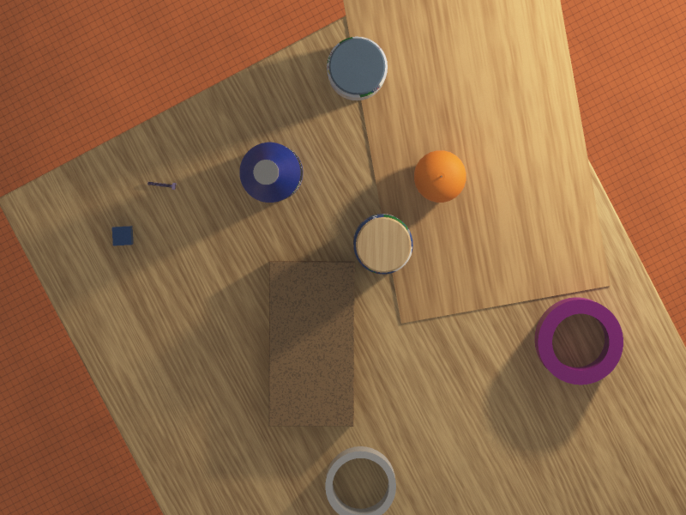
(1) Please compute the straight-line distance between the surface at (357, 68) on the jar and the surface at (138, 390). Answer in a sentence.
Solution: Measured point to point, the surface at (357, 68) on the jar and the surface at (138, 390) are 0.54 m apart.
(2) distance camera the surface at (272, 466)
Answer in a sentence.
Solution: The depth of the surface at (272, 466) is 2.68 m.
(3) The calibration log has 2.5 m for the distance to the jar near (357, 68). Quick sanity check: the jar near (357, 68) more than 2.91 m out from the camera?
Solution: nope
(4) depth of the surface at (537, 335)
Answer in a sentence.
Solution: In camera coordinates, the surface at (537, 335) has a depth of 2.61 m.
